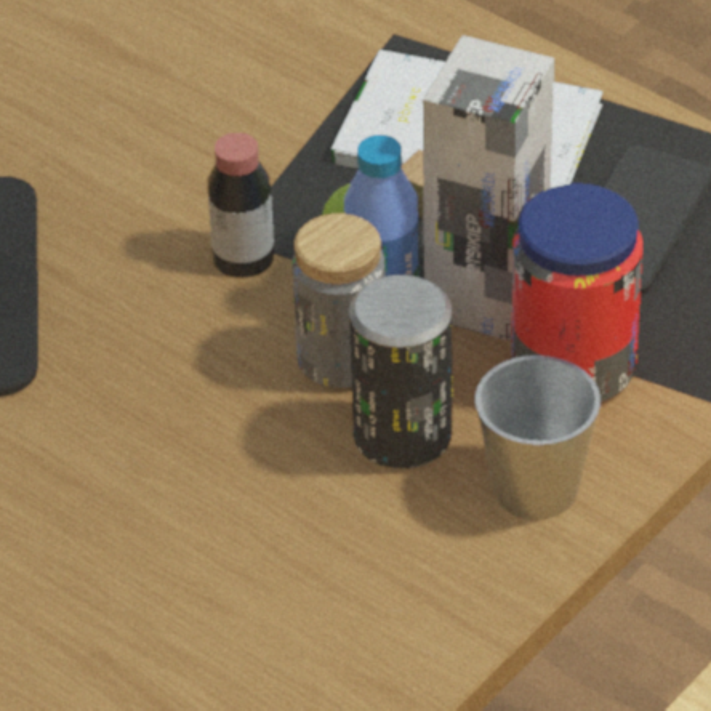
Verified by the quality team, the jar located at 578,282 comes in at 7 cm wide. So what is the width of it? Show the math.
Real size: about 7.0 cm (given)
No estimate is needed, so the answer is 7.0 cm.
